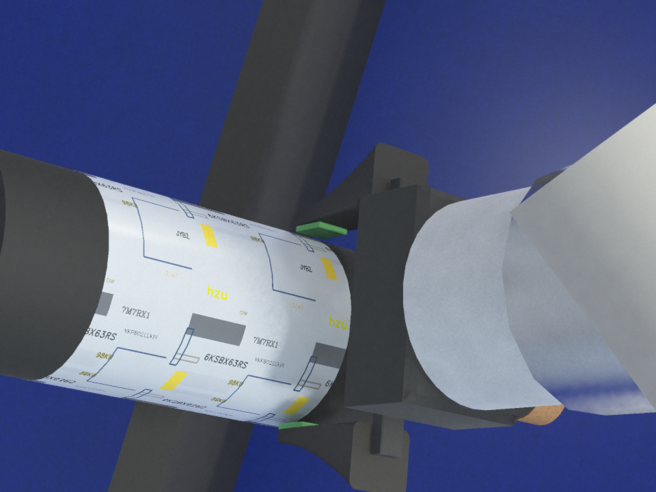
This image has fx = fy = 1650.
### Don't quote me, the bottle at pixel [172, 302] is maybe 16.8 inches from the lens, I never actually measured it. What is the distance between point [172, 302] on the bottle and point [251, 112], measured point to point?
6.7 inches.

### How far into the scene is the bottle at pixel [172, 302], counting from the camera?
22.5 inches.

